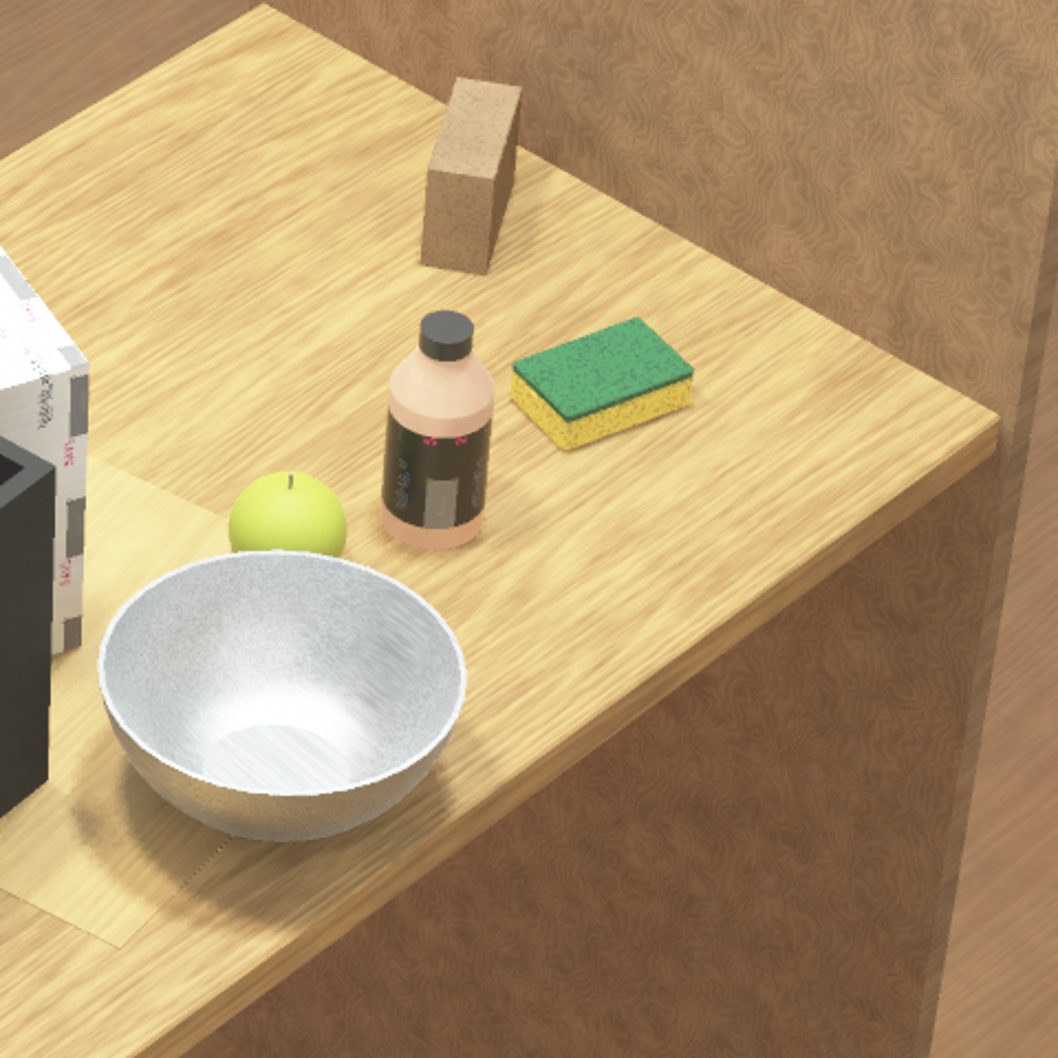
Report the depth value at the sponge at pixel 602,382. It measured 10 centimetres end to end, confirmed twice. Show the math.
Real size = 10.0 cm (as stated)
Opposite edges: (525, 411), (678, 354)
Size in pixels = √((678 - 525)² + (411 - 354)²) = 163 px
Focal length ≈ 5910 px
Distance = focal length × real size / size in pixels = 5910 × 10.0 / 163 = 362.6 cm
